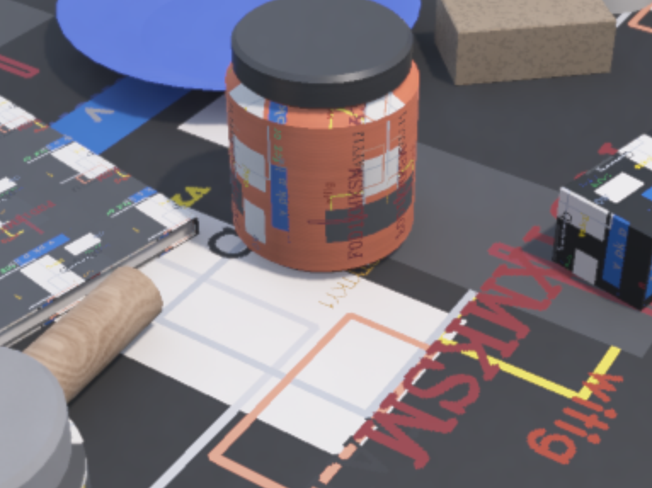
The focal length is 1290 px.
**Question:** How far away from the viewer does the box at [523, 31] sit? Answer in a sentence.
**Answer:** It's 645 mm away.

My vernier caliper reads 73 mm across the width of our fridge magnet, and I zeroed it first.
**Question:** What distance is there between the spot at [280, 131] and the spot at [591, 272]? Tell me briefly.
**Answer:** approx 143 mm

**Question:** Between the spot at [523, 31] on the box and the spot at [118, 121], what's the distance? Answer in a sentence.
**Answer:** My estimate is 206 mm.

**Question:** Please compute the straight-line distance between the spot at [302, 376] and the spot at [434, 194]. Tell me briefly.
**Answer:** Looks like 131 mm.

